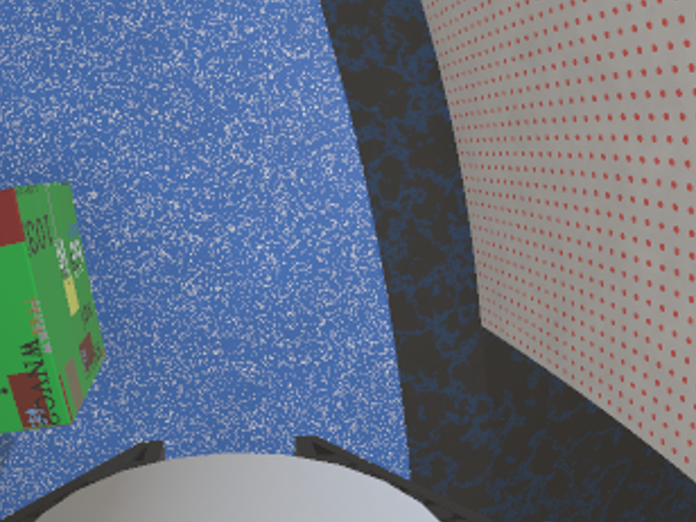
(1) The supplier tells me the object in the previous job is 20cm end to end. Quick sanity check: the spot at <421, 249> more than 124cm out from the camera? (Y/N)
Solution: N
